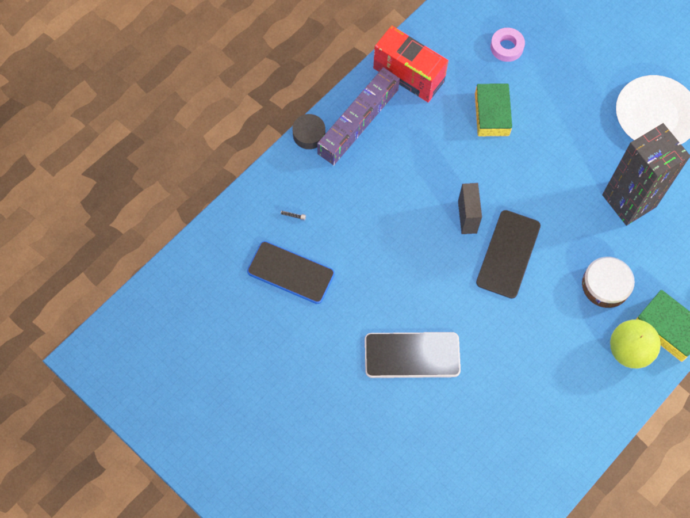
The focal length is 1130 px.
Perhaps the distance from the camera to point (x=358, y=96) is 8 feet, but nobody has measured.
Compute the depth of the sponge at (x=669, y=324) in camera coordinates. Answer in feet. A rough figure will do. 6
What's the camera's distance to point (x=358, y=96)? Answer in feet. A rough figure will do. 7
